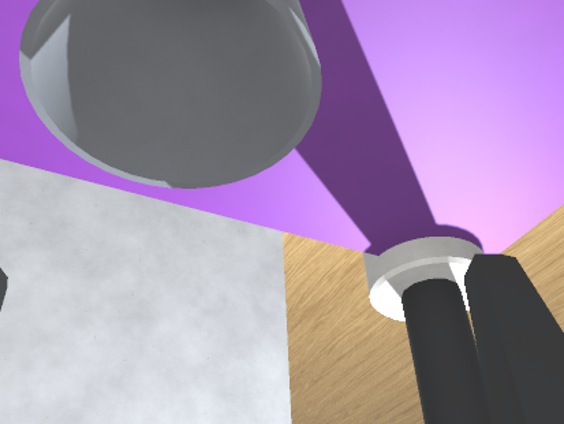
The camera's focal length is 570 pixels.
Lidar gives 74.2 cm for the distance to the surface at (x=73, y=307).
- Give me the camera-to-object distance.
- 74.2 cm
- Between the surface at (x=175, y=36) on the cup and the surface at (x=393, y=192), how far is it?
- approximately 21.2 cm
